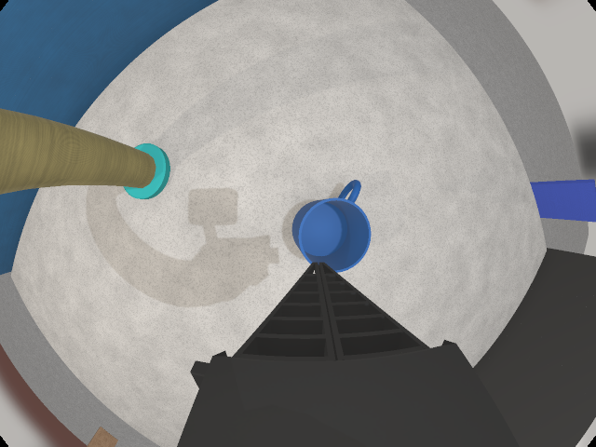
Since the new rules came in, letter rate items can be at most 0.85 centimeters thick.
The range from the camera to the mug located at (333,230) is 34.7 centimeters.
